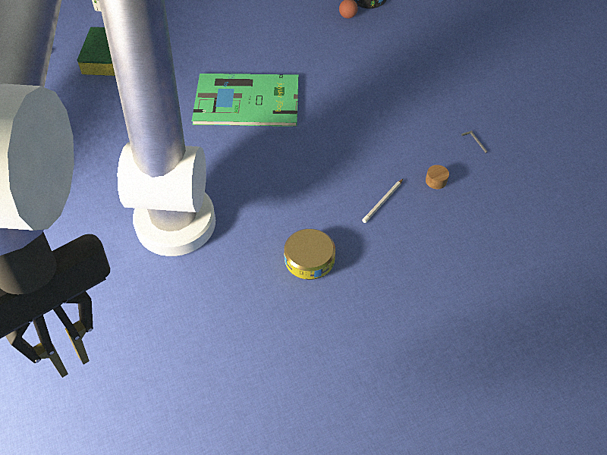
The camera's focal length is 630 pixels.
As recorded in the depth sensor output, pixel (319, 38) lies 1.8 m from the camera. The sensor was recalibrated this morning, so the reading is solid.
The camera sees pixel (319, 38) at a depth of 1.8 m.
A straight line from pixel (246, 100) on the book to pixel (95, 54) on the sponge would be 0.428 m long.
